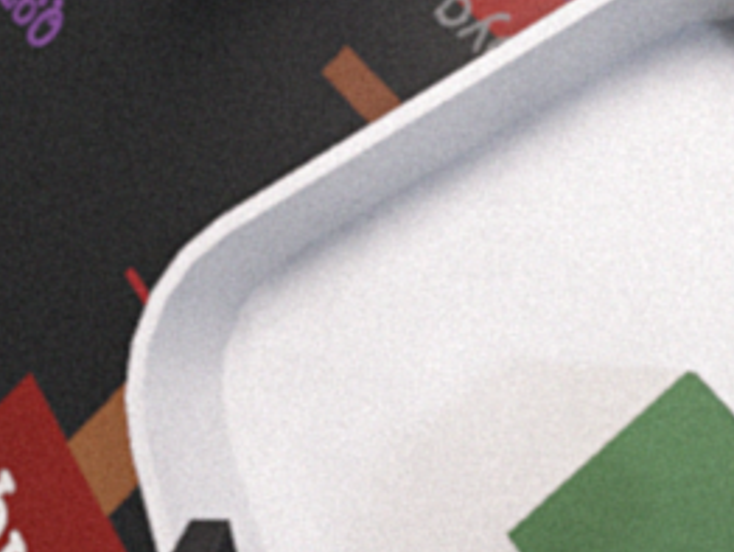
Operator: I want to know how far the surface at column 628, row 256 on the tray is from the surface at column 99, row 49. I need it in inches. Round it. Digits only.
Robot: 10
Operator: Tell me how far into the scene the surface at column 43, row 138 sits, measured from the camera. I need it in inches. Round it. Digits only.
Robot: 13
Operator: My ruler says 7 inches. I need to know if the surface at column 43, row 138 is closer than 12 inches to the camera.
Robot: yes
